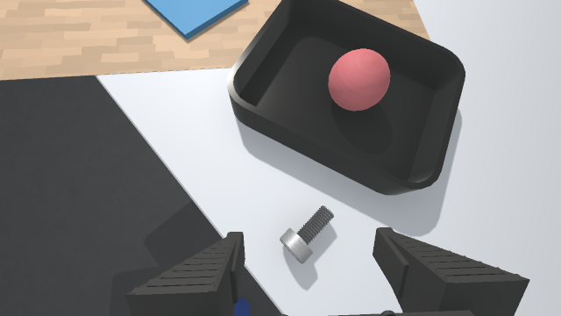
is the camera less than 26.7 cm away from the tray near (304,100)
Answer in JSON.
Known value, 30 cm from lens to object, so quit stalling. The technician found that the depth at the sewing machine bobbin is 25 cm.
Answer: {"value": false}
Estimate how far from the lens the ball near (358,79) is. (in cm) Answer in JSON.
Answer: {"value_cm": 23.8}
